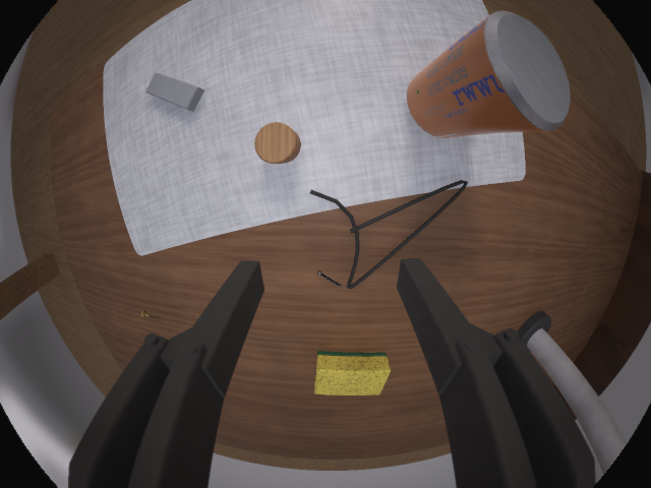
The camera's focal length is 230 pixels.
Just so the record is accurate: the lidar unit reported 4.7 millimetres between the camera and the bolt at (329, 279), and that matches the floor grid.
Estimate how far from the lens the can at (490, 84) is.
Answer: approx. 63 millimetres
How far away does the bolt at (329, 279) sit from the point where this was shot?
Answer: I think there's been a mix-up: it looks like 219 millimetres, not 4.7 millimetres.
